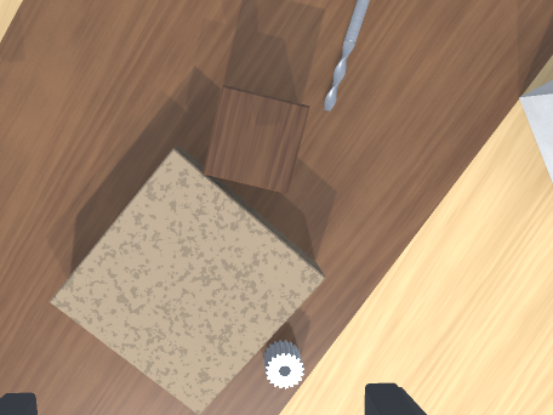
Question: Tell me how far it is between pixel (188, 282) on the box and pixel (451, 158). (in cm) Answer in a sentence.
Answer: In the real scene, pixel (188, 282) on the box and pixel (451, 158) are separated by 15.2cm, point to point.

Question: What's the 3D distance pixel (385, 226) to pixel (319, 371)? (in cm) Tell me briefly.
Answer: Straight-line distance, pixel (385, 226) to pixel (319, 371): 9.1cm.

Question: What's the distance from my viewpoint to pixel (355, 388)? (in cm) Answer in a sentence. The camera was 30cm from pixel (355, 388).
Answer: Pixel (355, 388) is at a depth of 30cm.

